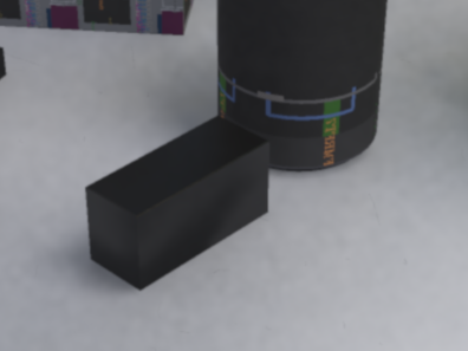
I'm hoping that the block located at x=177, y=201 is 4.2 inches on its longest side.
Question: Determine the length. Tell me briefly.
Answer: Roughly 3.3 inches at its longest.

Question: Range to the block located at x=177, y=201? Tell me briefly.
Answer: 21.2 inches.

